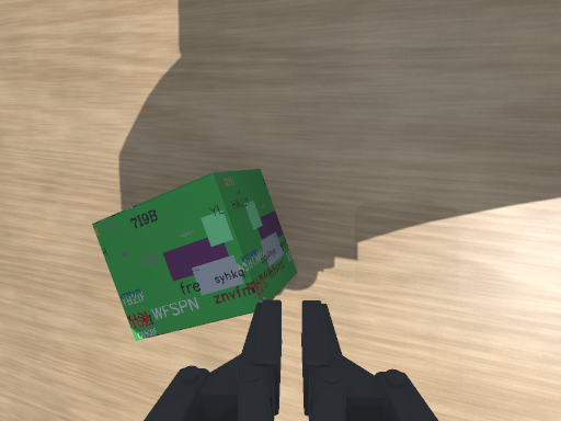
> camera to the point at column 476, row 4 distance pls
0.137 m
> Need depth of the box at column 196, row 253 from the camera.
0.137 m
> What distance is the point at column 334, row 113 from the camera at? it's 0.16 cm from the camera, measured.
About 0.16 m, going by the photo. Is 0.16 cm a typo?
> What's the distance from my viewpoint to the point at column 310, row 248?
0.173 m
